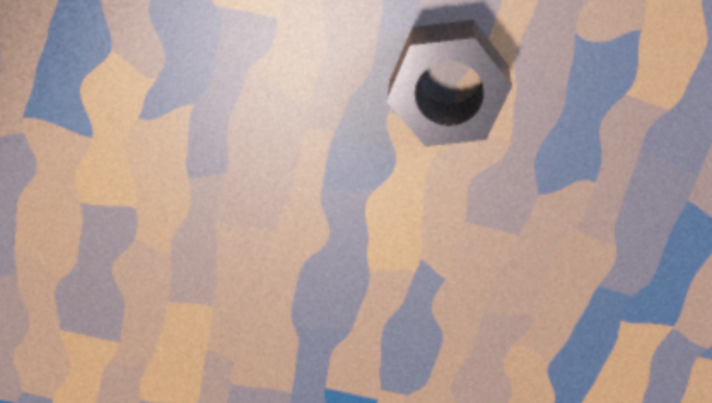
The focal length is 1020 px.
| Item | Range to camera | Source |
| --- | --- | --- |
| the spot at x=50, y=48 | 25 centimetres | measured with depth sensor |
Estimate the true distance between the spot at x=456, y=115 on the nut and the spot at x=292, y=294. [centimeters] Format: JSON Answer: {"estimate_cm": 7.2}
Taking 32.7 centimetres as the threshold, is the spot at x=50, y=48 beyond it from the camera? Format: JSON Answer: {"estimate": false}
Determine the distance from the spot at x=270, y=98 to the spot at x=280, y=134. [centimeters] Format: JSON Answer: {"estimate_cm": 1}
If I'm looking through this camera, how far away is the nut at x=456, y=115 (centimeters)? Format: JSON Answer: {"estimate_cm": 24.1}
